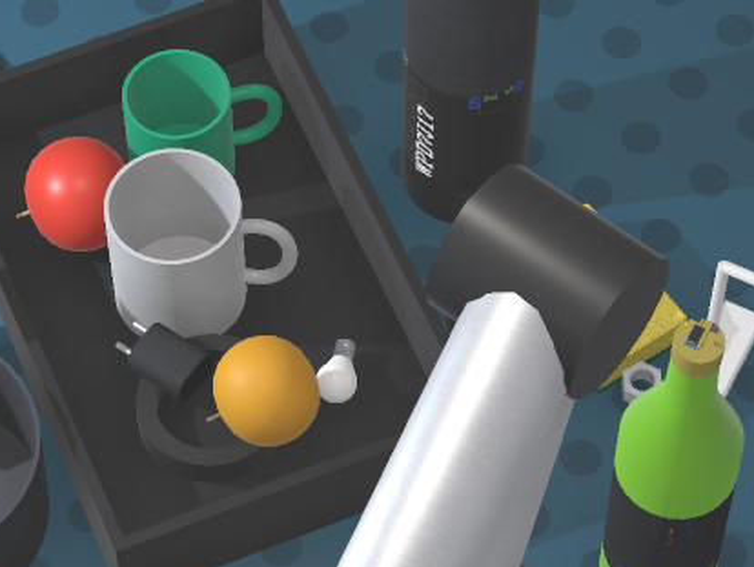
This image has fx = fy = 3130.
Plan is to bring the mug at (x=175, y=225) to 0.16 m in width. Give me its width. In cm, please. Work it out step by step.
Distance: about 212.3 cm
Edges: (111, 182), (240, 311)
Size in pixels = sqrt((240 - 111)^2 + (311 - 182)^2) = 182 px
True size = distance * size in pixels / focal length = 212.3 * 182 / 3130 = 12.3 cm
